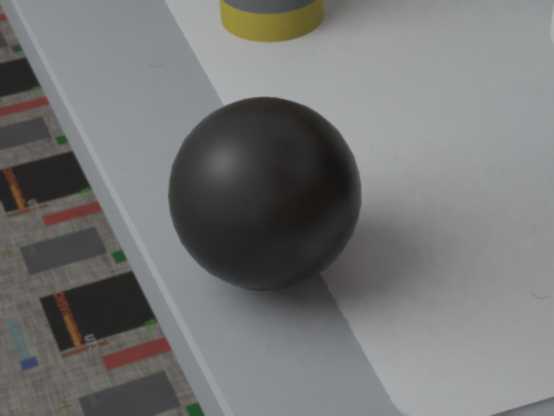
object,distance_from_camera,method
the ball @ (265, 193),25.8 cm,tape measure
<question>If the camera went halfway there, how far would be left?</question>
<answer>12.9 cm</answer>
